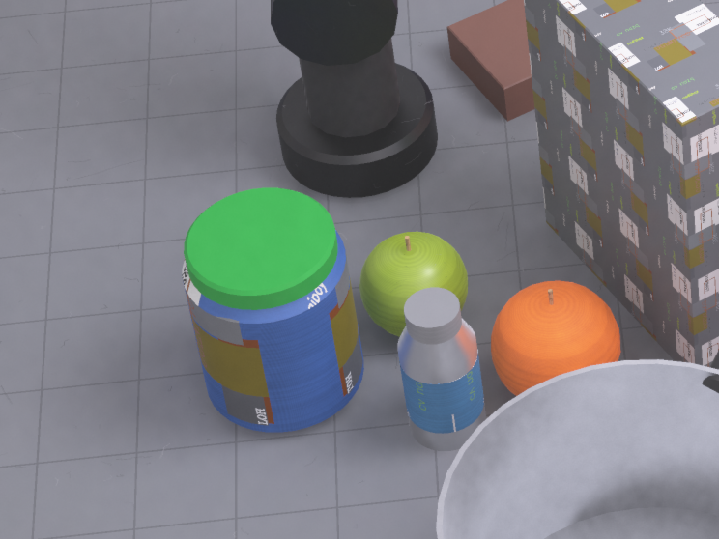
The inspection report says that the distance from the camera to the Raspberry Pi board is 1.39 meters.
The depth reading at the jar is 1.65 meters.
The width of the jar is 0.09 meters.
